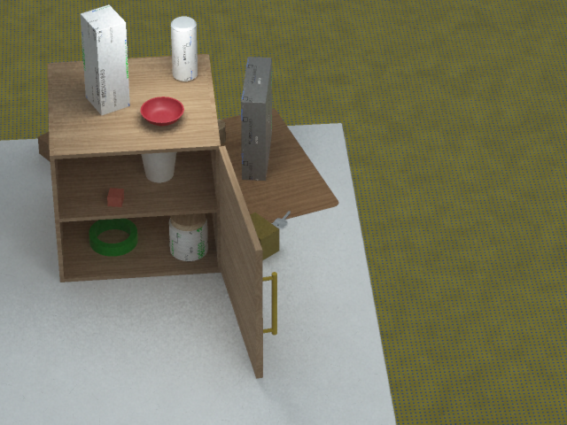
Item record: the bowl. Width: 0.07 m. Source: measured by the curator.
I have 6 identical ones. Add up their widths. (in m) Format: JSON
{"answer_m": 0.42}
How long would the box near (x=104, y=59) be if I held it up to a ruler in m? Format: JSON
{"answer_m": 0.18}
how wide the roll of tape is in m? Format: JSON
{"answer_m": 0.08}
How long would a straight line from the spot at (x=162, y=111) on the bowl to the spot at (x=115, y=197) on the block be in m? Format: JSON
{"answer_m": 0.16}
